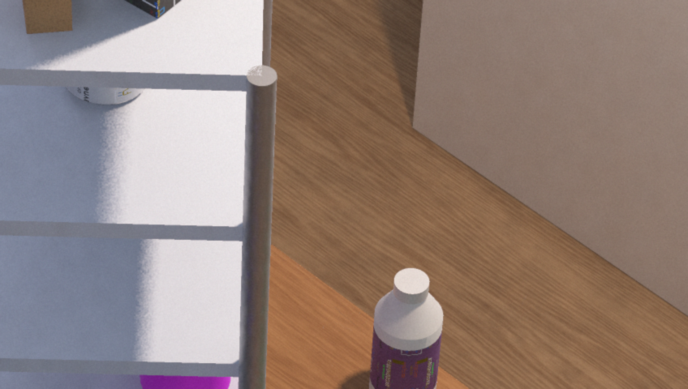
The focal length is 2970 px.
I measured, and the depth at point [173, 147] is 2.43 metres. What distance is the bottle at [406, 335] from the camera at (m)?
2.84

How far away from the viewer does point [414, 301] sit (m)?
2.82

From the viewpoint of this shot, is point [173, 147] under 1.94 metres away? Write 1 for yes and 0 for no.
0

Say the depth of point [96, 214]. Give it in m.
2.37

